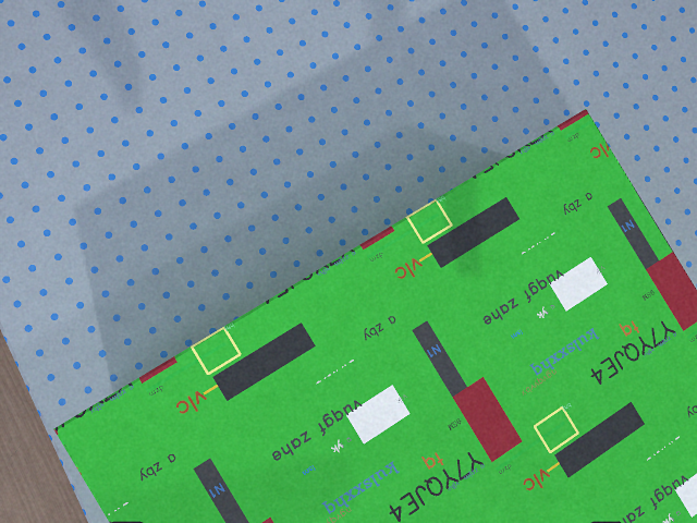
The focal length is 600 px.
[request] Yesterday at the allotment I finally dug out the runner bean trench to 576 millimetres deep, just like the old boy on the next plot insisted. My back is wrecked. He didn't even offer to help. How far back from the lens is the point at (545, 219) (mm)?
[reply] roughly 189mm
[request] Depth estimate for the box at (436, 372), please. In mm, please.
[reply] roughly 181mm
